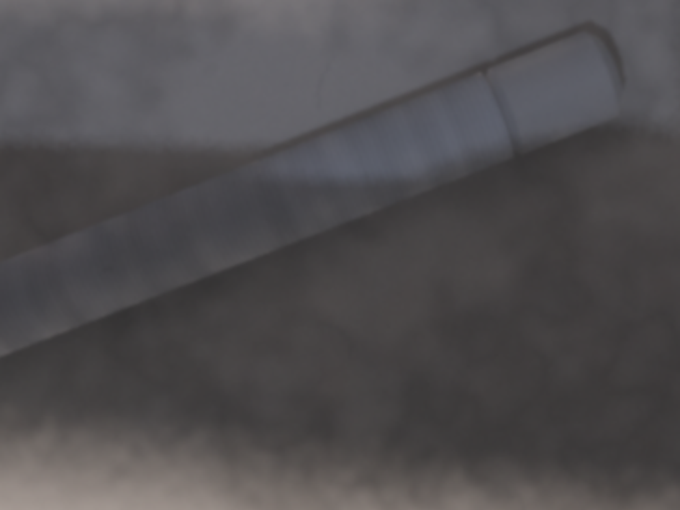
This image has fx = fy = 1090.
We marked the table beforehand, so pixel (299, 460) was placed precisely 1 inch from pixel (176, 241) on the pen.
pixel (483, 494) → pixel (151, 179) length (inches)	1.7
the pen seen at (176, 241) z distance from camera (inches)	3.9
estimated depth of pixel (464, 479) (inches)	4.2
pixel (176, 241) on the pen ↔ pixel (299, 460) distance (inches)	1
